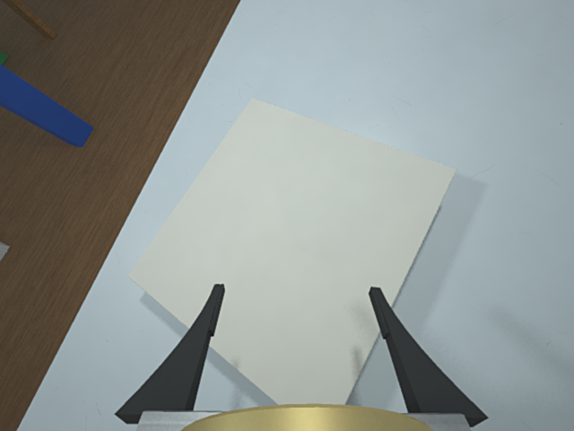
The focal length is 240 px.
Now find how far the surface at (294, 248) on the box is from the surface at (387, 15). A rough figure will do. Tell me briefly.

Around 0.33 metres.

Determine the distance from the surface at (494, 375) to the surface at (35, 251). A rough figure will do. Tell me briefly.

Looks like 1.65 metres.

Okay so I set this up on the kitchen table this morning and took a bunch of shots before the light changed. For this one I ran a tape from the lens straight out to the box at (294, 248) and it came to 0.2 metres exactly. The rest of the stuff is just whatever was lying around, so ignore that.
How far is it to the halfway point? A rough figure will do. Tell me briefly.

That comes to 0.1 metres.

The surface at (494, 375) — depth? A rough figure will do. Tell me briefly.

Depth: 0.18 metres.

